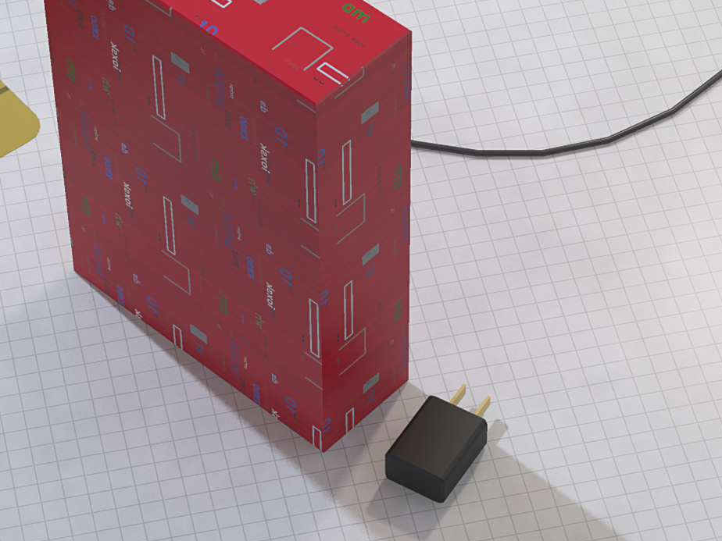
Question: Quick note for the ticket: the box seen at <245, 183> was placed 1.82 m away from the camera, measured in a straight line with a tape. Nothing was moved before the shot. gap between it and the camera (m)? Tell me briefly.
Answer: It's 1.82 m, as stated.

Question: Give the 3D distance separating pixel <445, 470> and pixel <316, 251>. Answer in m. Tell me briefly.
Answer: It comes to 0.18 m.

